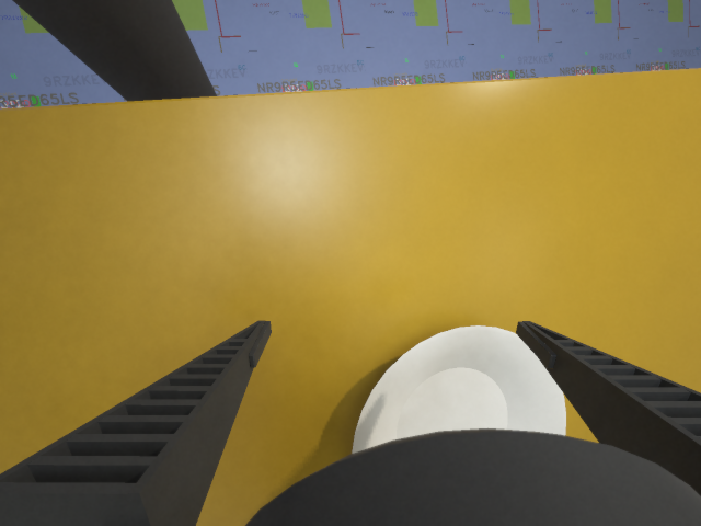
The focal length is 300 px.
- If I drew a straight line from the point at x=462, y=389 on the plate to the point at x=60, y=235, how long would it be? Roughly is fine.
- 24 centimetres.
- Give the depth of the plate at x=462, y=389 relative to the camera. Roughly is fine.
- 20 centimetres.
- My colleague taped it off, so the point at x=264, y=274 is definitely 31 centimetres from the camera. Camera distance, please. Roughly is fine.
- 31 centimetres.
